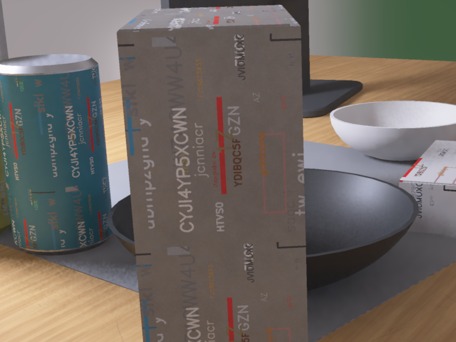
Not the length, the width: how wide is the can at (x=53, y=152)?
about 6.4 centimeters
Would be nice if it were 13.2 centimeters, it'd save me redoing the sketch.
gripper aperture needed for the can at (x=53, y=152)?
about 6.4 centimeters
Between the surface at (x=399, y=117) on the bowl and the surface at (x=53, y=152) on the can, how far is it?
about 40.6 centimeters
